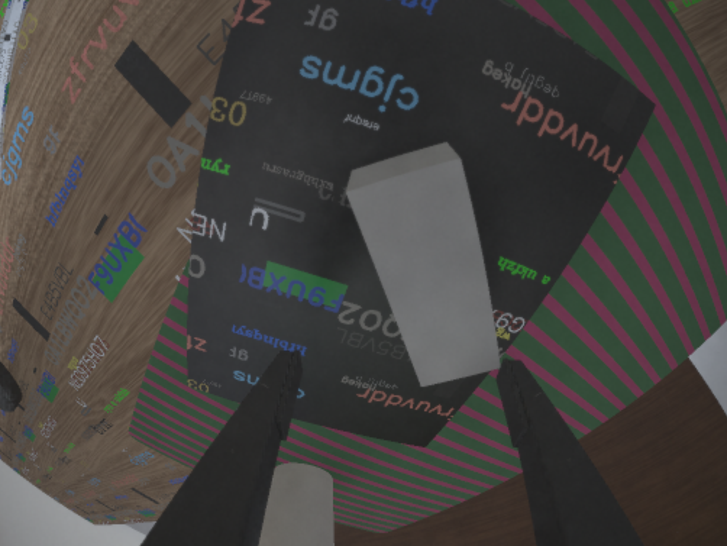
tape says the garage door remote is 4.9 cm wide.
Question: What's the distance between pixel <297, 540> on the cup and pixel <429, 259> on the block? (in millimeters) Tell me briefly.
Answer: roughly 199 mm

